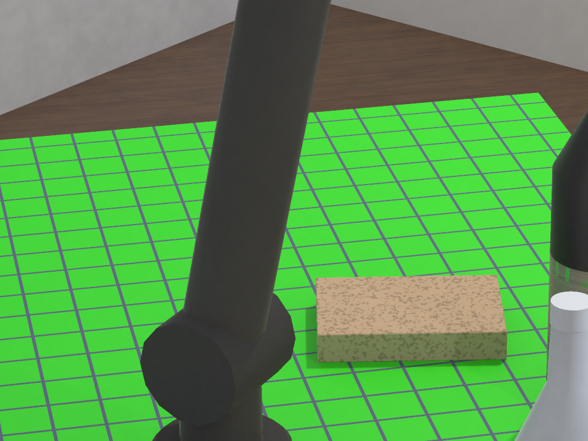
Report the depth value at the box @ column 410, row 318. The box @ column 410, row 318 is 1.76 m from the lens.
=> The stated value is 1.76 m.
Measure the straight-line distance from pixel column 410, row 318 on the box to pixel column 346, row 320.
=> I get 0.04 m.
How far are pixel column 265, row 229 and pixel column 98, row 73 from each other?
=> 2.51 m
